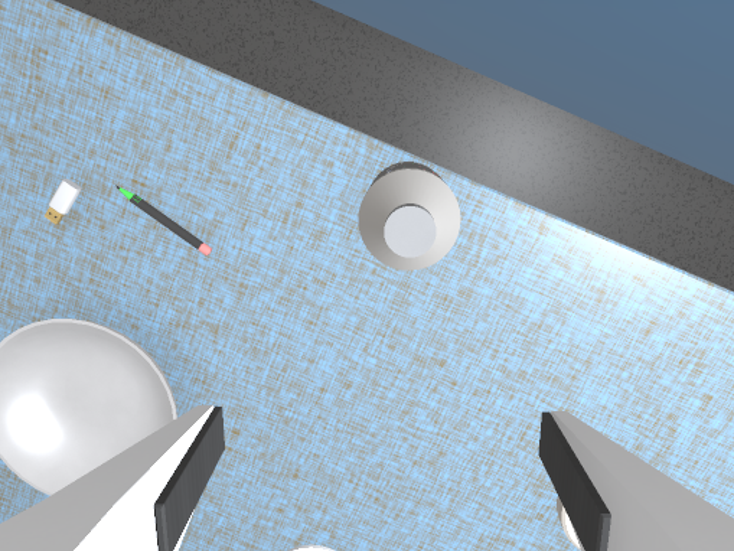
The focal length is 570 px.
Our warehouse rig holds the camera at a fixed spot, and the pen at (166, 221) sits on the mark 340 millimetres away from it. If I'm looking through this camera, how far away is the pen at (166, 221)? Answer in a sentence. The stated value is 340 millimetres.
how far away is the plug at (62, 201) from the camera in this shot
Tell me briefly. 339 millimetres.
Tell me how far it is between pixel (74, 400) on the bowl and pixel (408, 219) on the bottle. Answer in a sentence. It comes to 275 millimetres.
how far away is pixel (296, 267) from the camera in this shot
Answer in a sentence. The camera is 348 millimetres from pixel (296, 267).
